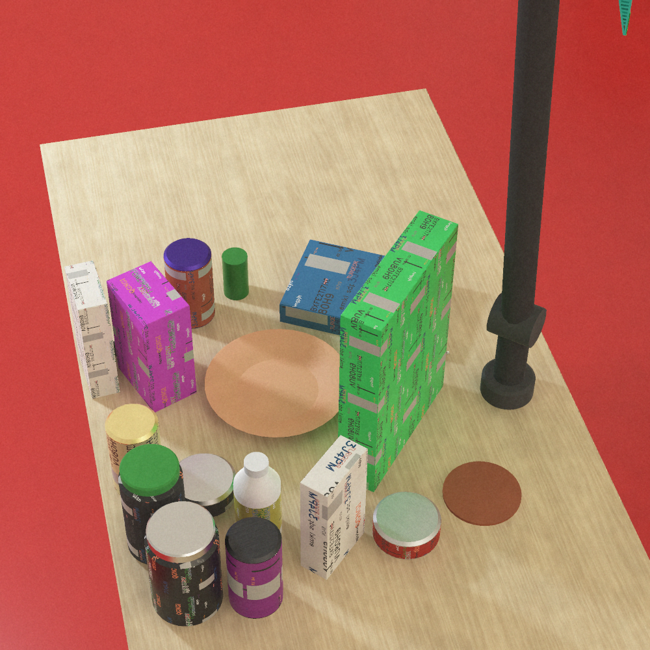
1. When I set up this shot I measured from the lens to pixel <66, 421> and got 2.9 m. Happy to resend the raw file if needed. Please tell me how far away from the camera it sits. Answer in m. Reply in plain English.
It's 2.9 m away.
